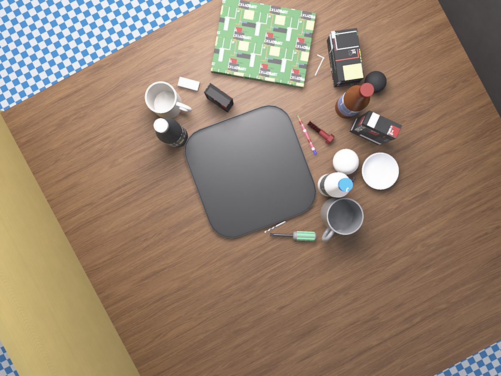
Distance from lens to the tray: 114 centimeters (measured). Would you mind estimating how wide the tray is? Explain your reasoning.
Distance ≈ 114.0 cm (given)
Endpoints: (197, 190), (302, 152)
Size in pixels = √((302 − 197)² + (190 − 152)²) = 112 px
Focal length ≈ 480 px
Actual size = distance × size in pixels / focal length = 114.0 × 112 / 480 = 26.6 cm
